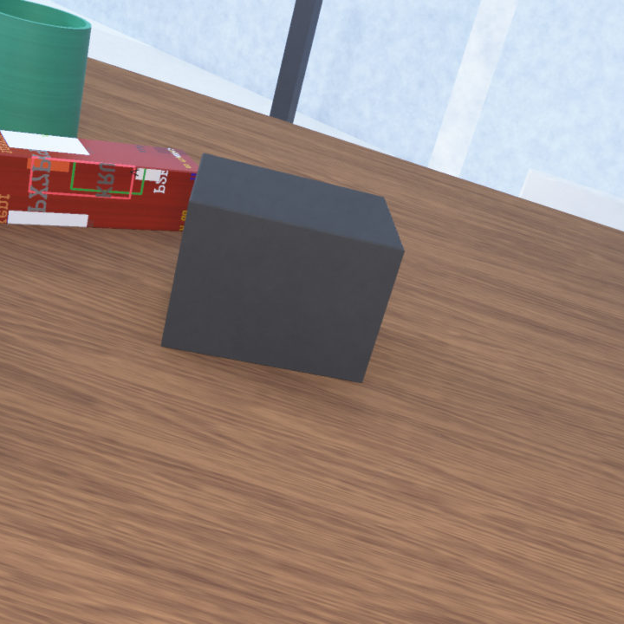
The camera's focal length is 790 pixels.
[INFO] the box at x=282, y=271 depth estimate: 370 millimetres
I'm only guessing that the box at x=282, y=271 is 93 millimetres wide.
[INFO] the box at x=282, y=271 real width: 100 millimetres
